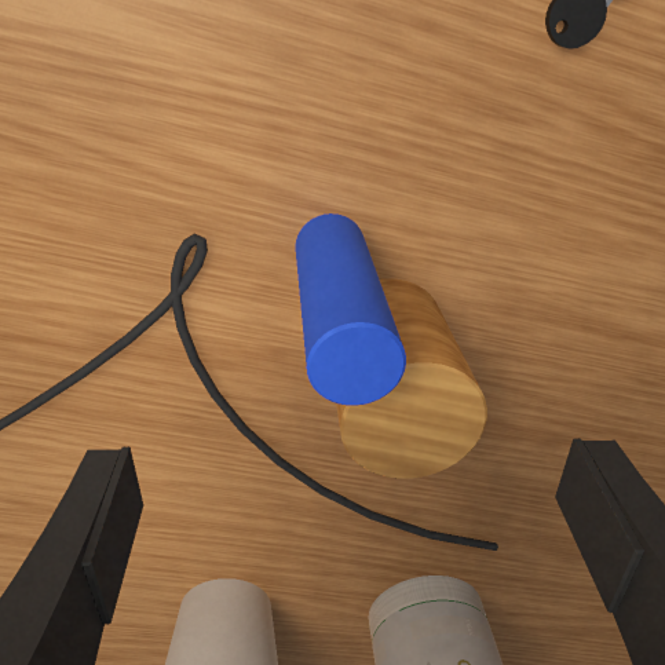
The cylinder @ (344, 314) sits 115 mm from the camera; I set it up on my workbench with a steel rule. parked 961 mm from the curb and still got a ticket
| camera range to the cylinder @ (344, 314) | 115 mm |
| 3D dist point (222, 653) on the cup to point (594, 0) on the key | 224 mm |
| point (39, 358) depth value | 178 mm |
